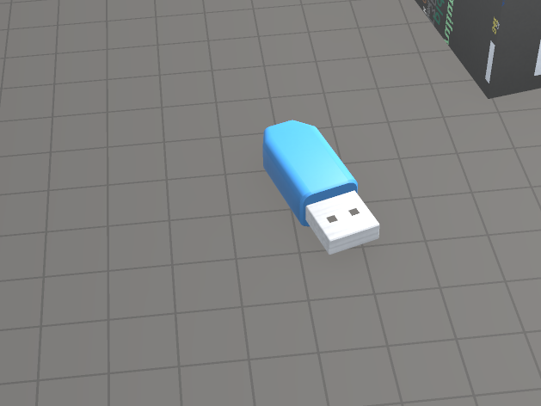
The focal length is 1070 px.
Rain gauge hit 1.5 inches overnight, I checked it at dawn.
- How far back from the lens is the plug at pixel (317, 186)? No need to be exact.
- It's 9 inches away.
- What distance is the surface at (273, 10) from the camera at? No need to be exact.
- Estimated at 12 inches.
